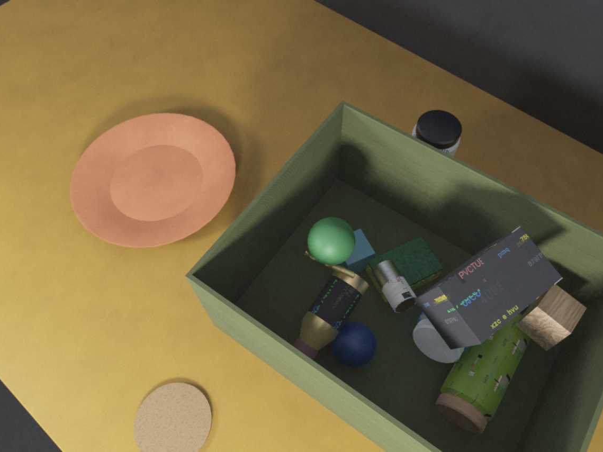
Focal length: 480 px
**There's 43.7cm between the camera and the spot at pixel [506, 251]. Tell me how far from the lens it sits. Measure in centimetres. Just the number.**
43.7

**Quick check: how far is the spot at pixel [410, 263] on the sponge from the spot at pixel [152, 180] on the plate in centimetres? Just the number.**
37.5

